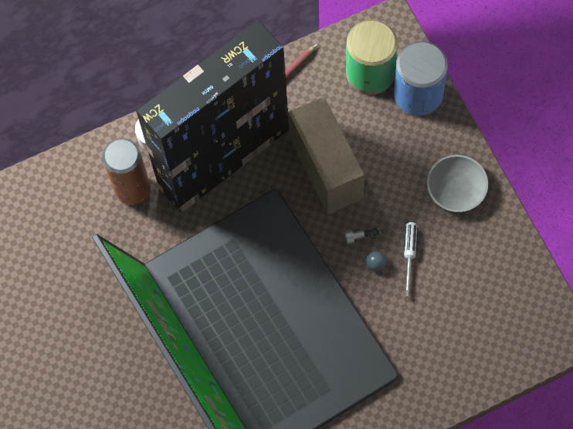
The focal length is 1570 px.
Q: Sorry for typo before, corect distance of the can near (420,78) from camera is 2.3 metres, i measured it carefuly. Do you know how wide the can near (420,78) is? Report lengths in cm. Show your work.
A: Depth = 230.0 cm, as given
Edge pixels: (395, 74), (445, 82)
Apparent size = √((445 − 395)² + (82 − 74)²) = 51 px
Real size = depth × apparent size ÷ focal length = 230.0 × 51 ÷ 1570 = 7.5 cm
